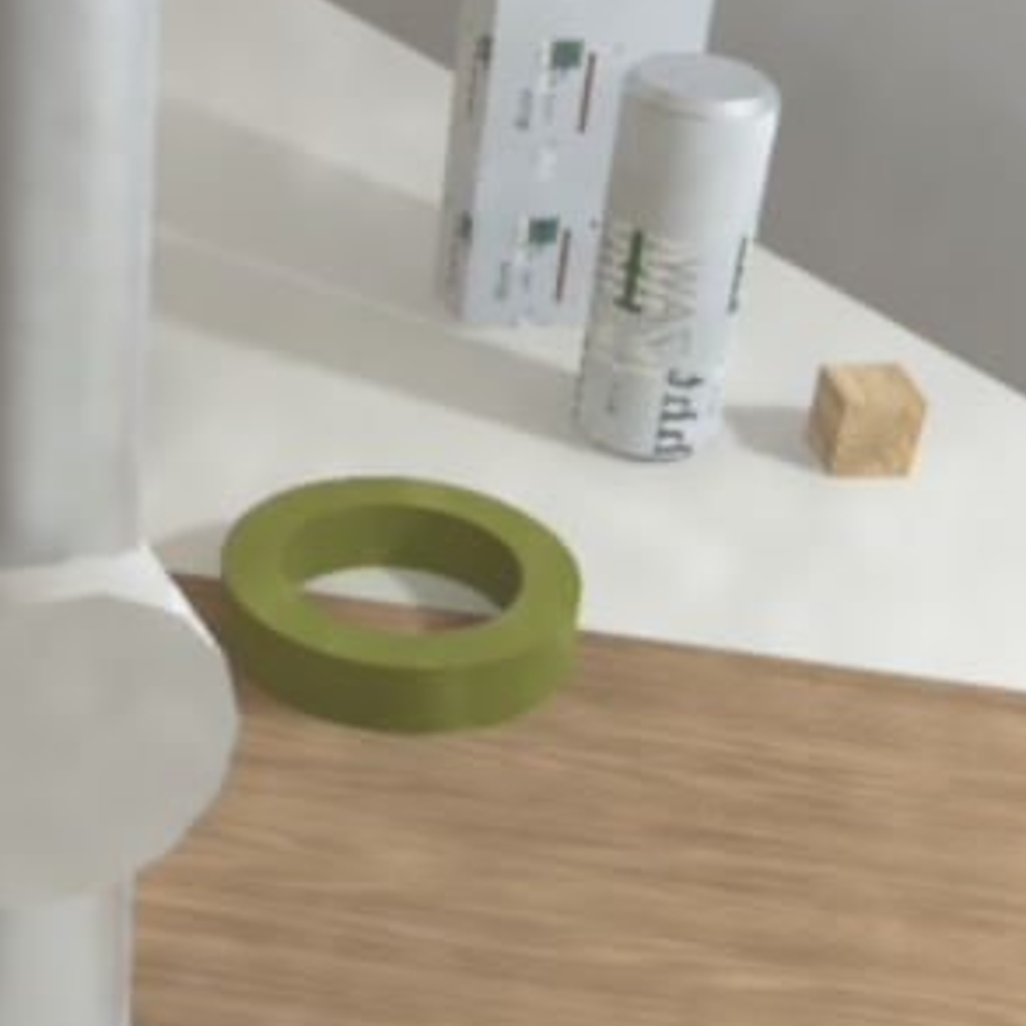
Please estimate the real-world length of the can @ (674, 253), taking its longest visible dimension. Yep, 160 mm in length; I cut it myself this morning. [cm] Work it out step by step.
Actual size ≈ 16.0 cm, as given
No estimate is needed, so the answer is 16.0 cm.
